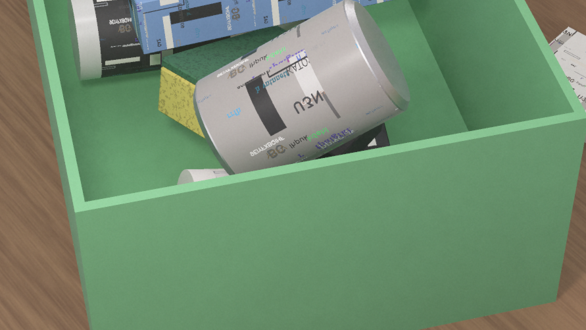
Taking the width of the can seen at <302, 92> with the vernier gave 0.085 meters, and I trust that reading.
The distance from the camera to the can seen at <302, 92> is 1.036 meters.
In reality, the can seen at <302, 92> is 0.085 meters wide.
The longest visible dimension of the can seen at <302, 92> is 0.143 meters.
